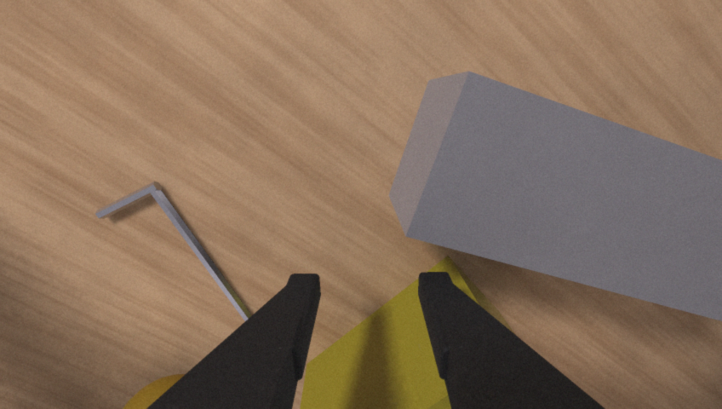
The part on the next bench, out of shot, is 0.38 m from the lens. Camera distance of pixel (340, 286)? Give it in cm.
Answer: In camera coordinates, pixel (340, 286) has a depth of 14.6 cm.
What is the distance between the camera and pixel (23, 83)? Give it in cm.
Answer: Pixel (23, 83) sits 11.3 cm from the camera.
